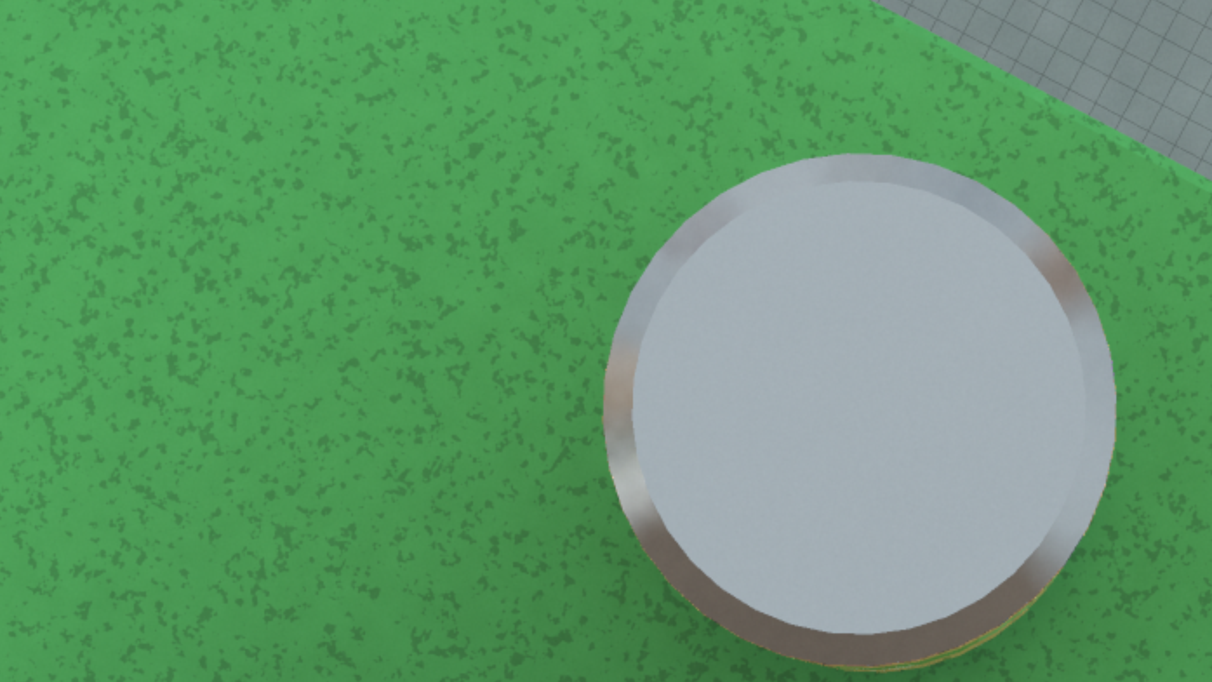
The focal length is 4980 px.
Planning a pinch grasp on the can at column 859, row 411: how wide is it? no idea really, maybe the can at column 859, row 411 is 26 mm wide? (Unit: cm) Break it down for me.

Depth ≈ 63.7 cm
Edges: (621, 315), (1096, 504)
Size in pixels = √((1096 - 621)² + (504 - 315)²) = 511 px
Actual size = depth × size in pixels / focal length = 63.7 × 511 / 4980 = 6.5 cm
